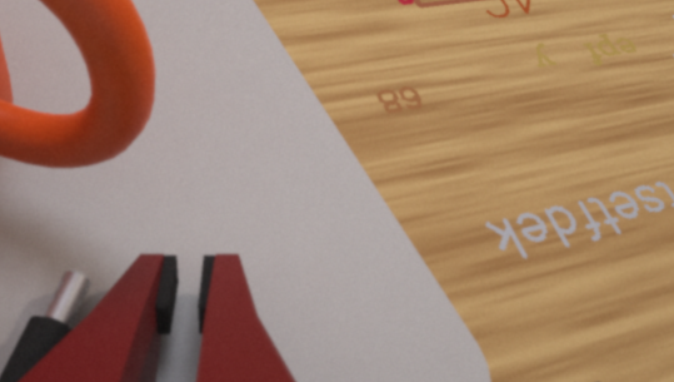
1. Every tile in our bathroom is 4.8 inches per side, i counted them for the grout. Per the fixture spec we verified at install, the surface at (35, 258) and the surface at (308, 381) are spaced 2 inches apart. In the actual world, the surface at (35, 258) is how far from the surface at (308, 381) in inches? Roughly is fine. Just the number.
2
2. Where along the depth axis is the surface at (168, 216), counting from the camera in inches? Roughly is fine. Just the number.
5
